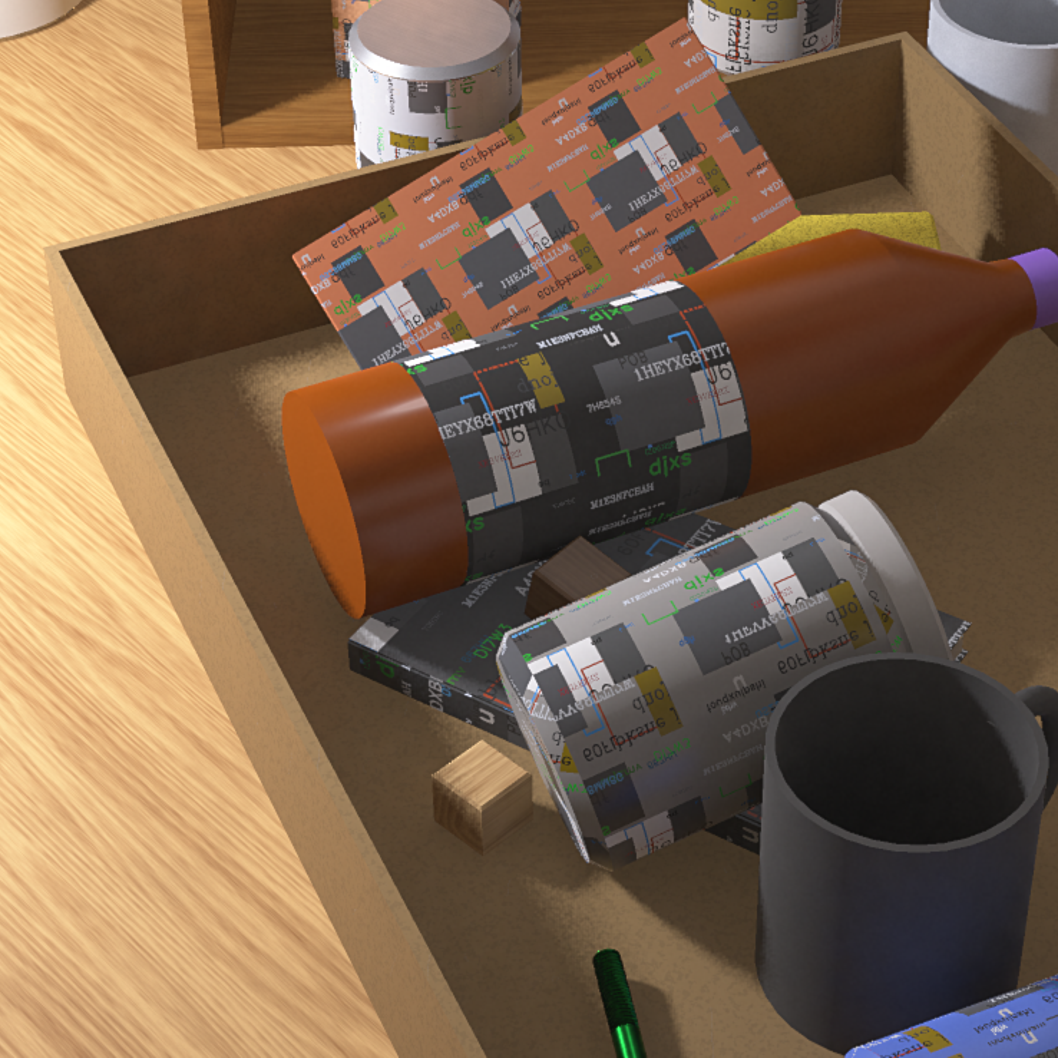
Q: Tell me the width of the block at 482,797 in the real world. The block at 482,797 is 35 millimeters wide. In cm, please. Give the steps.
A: Actual span ≈ 3.5 cm, as given
So the width is 3.5 cm.
